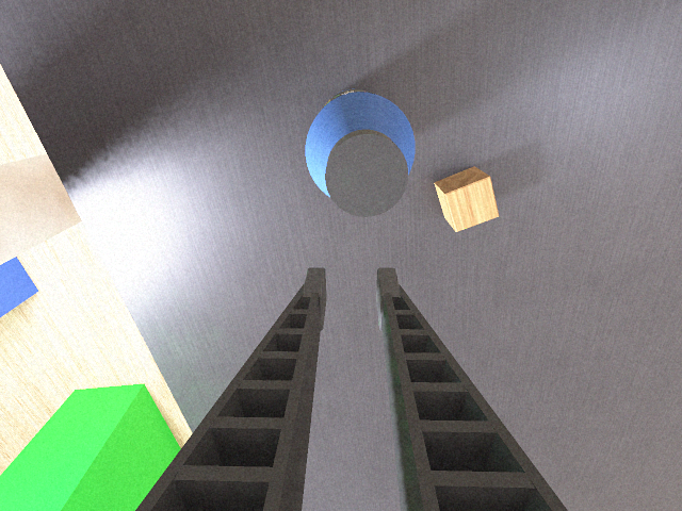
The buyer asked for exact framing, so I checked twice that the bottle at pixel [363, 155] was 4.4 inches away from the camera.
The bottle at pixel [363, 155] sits 4.4 inches from the camera.
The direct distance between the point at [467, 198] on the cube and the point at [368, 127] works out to 5.4 inches.
